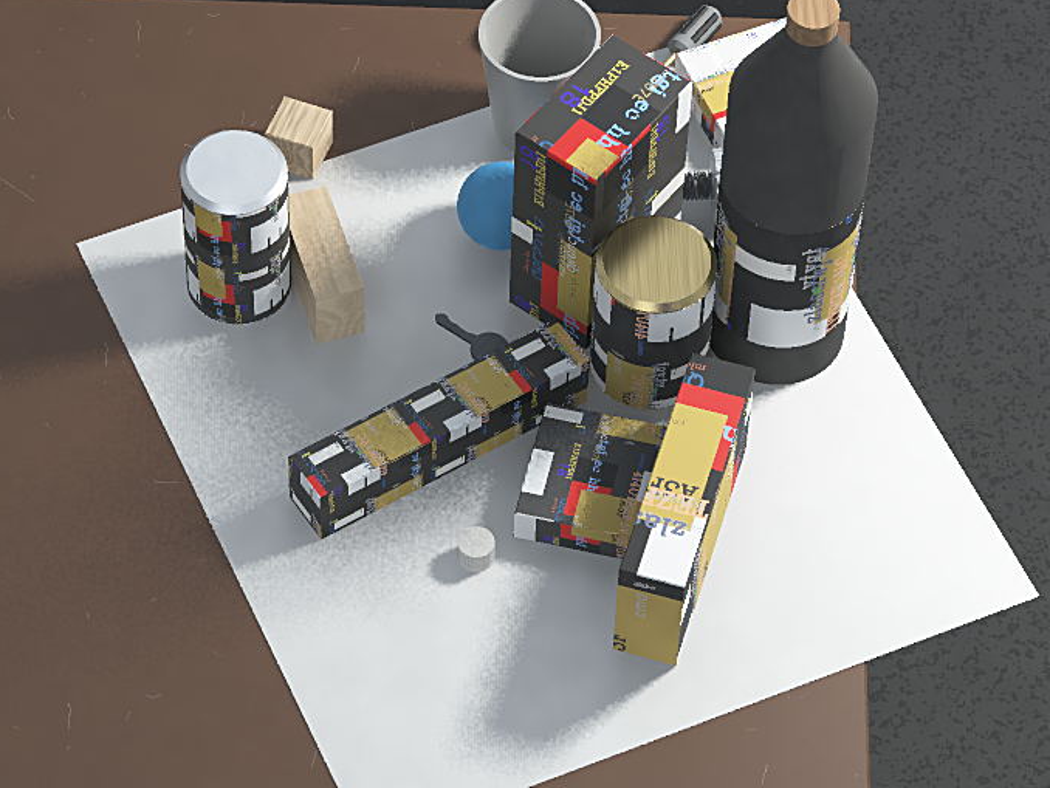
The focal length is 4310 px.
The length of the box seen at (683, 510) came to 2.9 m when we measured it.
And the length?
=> That 2.9 m doesn't fit this picture. I'd estimate 0.18 m.
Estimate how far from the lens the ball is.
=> Roughly 2.72 m
